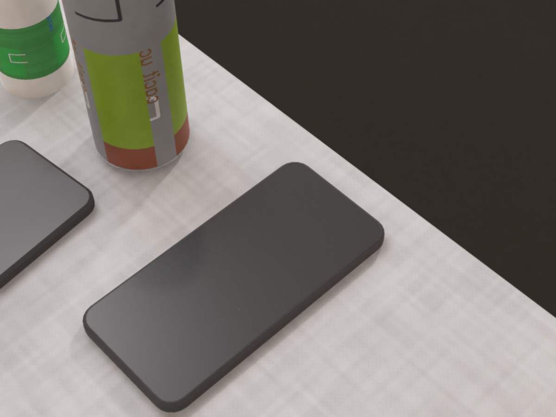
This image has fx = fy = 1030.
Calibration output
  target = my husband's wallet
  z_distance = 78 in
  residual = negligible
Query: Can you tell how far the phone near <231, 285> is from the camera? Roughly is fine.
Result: The depth is 20 in.
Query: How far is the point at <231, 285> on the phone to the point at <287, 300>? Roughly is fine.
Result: That's roughly 1 in.
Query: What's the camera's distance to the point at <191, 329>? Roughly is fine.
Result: The depth is 19 in.
